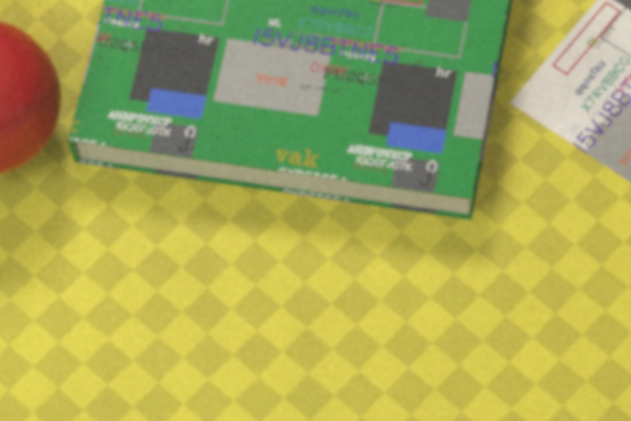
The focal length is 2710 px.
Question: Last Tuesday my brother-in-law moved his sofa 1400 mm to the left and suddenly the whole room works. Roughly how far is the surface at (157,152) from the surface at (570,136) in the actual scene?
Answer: 164 mm

